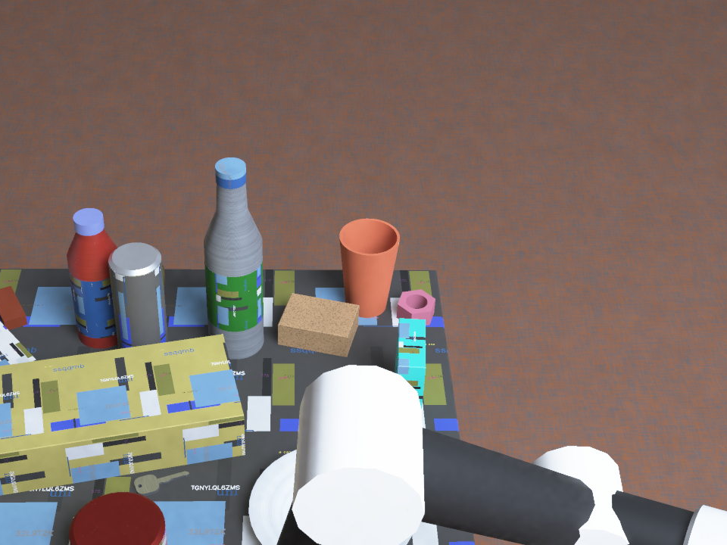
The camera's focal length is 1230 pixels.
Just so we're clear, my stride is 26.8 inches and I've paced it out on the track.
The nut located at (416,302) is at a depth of 54.9 inches.
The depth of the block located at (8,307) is 53.3 inches.
